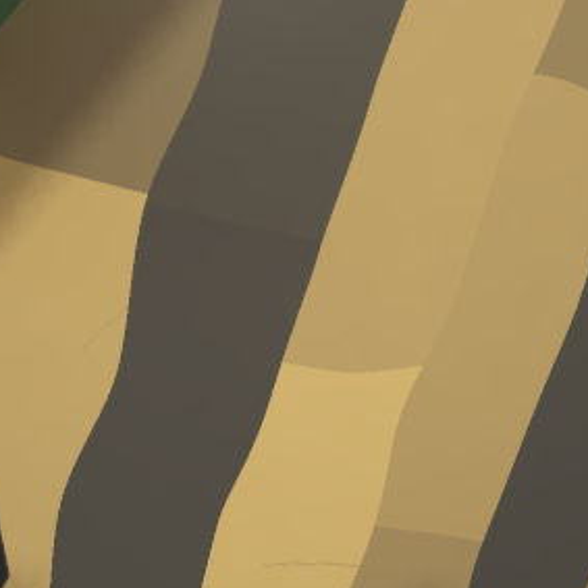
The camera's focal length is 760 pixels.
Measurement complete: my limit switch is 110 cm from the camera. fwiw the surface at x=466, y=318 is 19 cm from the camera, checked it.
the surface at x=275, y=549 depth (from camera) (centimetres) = 20
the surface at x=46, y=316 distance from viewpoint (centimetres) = 17
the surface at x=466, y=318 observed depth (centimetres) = 19
